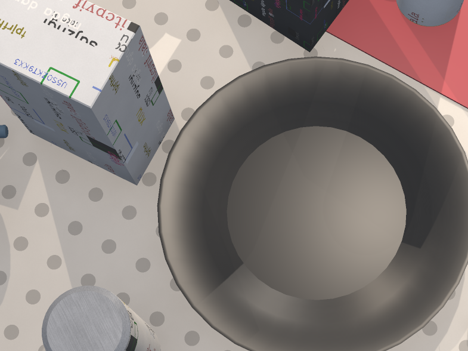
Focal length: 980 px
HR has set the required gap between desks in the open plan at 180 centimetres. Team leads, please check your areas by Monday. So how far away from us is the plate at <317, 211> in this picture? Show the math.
Physical size: about 23.1 cm
Edge pixels: (206, 100), (428, 322)
Apparent size = sqrt((428 - 206)^2 + (322 - 100)^2) = 314 px
Depth = focal length * physical size / apparent size = 980 * 23.1 / 314 = 72.1 cm
